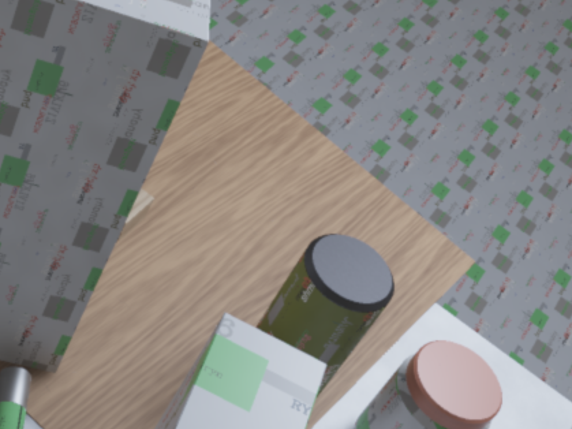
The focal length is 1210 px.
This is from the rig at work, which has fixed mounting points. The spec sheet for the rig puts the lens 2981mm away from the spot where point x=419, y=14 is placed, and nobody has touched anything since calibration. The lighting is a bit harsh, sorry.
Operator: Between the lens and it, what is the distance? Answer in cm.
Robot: 298.1
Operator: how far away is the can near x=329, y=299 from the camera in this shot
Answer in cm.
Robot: 78.7
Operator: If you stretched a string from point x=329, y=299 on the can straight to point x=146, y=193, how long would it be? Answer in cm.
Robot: 20.3
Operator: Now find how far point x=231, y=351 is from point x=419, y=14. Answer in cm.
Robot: 240.8
